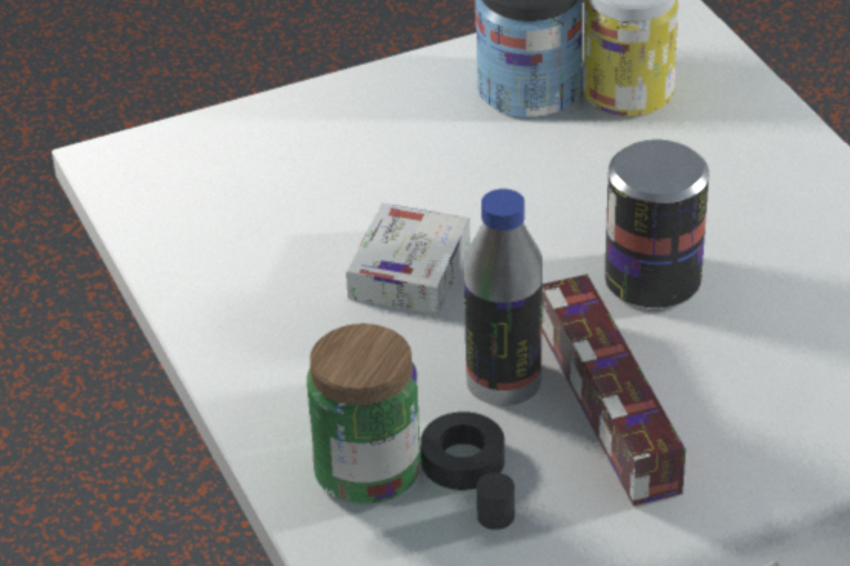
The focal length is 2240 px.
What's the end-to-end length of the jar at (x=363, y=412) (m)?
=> Along its longest axis, the jar at (x=363, y=412) measures 0.12 metres.
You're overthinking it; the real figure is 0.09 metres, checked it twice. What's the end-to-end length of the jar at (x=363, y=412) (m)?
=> The overall length of the jar at (x=363, y=412) works out to 0.09 metres.
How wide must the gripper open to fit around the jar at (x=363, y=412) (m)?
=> Measured across, the jar at (x=363, y=412) comes to 0.05 metres.
